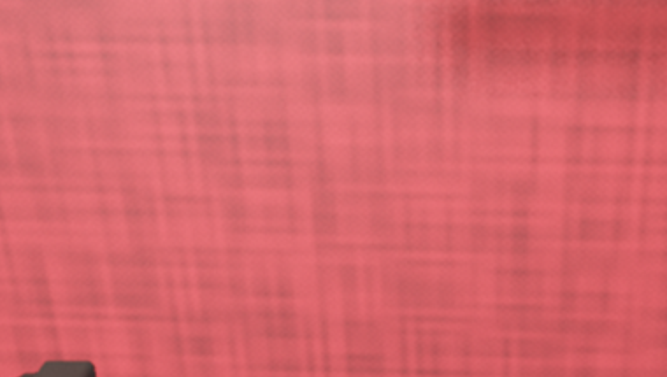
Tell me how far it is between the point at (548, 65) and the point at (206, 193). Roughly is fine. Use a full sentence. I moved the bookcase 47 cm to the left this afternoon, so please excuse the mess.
The direct distance between the point at (548, 65) and the point at (206, 193) works out to 9 cm.
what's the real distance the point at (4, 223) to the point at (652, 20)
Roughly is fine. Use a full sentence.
Between the point at (4, 223) and the point at (652, 20), the distance is 17 cm.
